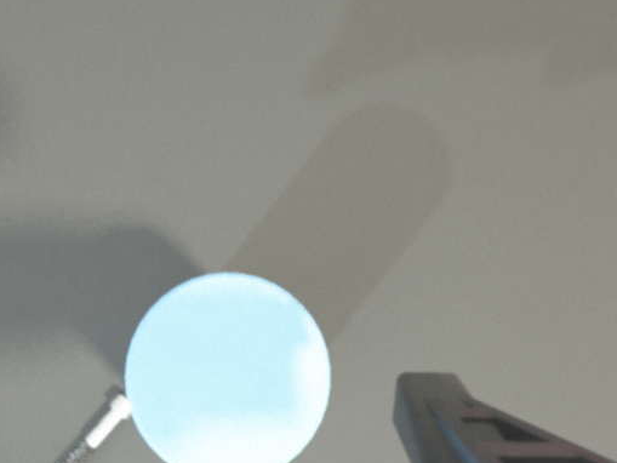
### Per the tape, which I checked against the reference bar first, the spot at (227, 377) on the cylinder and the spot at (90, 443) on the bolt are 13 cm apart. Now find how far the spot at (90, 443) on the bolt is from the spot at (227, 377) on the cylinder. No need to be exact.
13 cm

